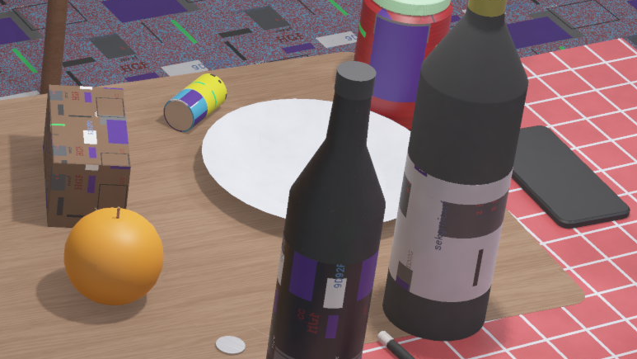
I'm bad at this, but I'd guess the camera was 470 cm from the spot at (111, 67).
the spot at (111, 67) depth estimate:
425 cm
